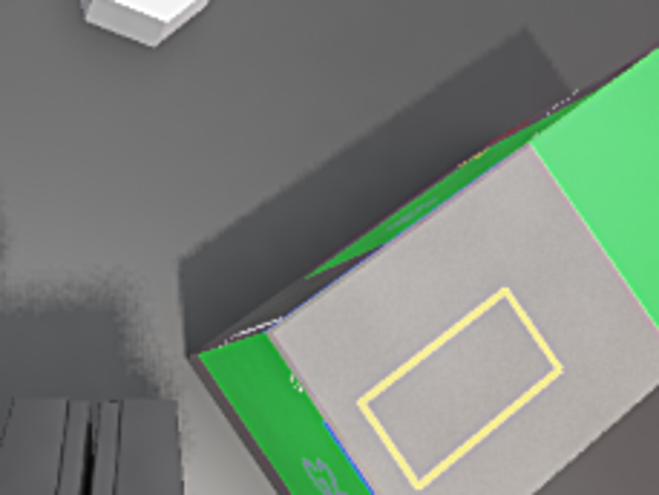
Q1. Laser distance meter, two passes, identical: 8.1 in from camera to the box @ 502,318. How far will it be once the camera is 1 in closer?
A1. 7.1 in

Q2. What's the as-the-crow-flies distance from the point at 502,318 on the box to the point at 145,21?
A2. 4.4 in

